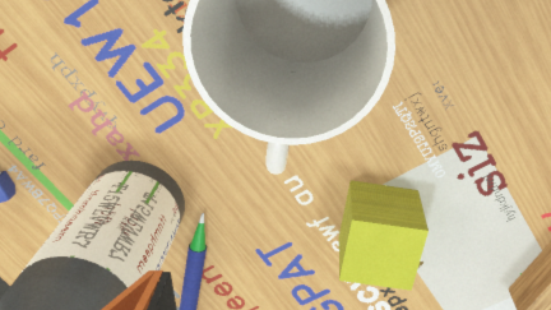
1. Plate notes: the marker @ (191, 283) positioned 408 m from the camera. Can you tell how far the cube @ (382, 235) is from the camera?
330 mm
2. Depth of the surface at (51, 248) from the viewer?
298 mm
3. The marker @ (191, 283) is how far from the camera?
Roughly 408 mm. The 408 m figure must have the wrong number or unit.
